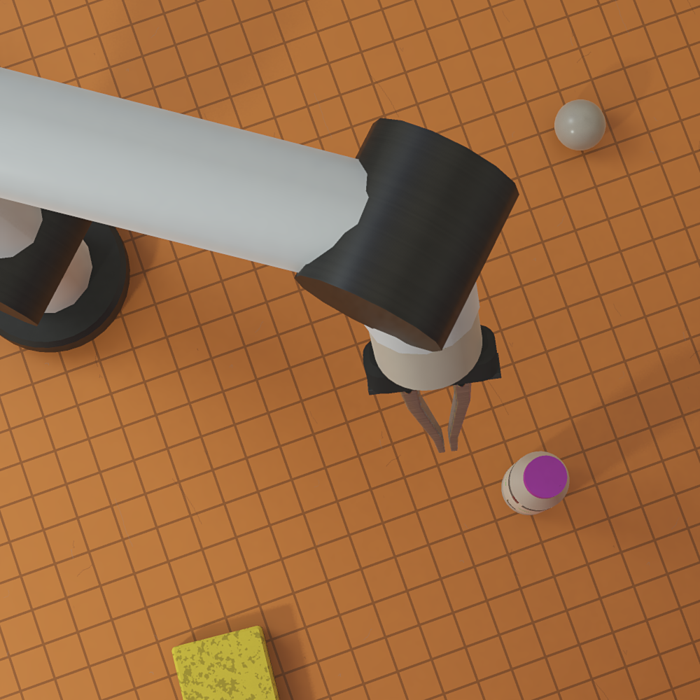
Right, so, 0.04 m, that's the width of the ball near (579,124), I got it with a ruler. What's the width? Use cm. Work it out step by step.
Physical size = 4.0 cm (from the question)
There's nothing to calculate: the width is 4.0 cm.
